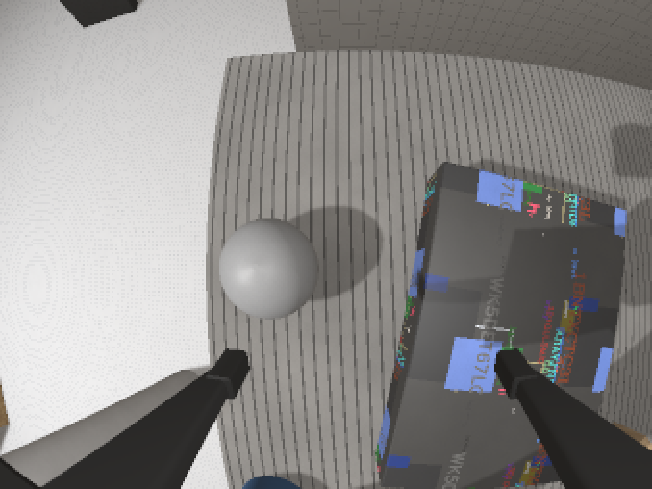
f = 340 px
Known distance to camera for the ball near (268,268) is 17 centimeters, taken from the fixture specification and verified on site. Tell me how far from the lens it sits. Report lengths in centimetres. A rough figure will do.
17
